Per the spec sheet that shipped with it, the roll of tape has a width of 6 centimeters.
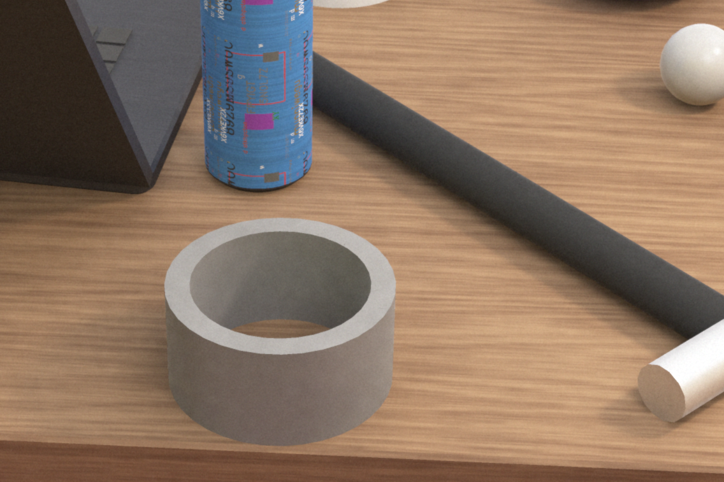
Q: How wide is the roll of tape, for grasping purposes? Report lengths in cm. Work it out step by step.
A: Real size: about 6.0 cm (from the question)
So the width is 6.0 cm.
